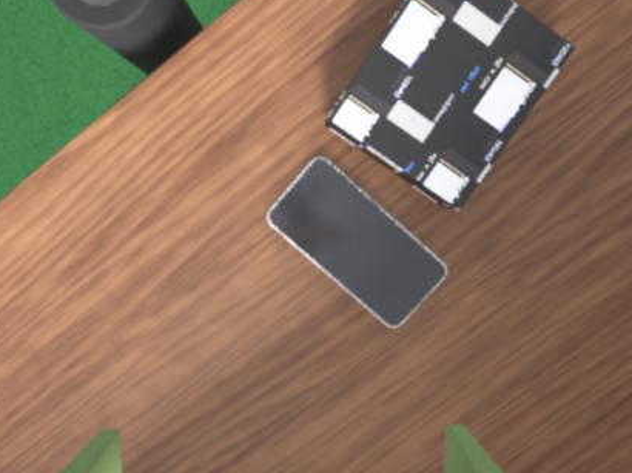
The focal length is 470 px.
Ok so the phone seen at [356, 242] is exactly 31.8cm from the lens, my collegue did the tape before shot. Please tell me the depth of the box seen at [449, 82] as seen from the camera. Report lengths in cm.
28.3
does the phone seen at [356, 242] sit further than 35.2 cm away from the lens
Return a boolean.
False
